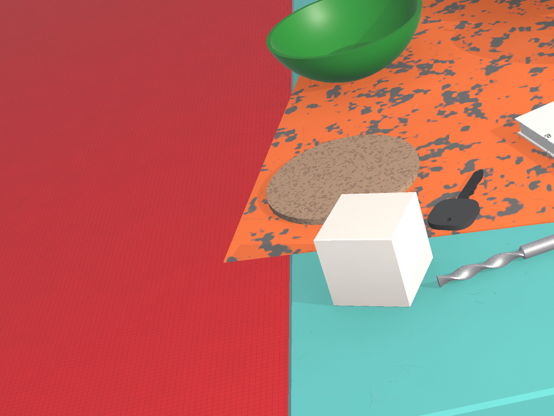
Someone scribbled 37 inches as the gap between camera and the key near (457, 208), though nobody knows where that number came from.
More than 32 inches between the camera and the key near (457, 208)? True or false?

false

